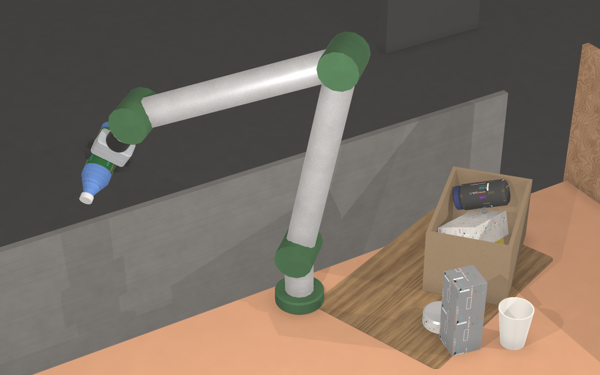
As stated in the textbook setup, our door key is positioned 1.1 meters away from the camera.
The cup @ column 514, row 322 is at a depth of 2.5 meters.
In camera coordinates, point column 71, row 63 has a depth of 5.5 meters.
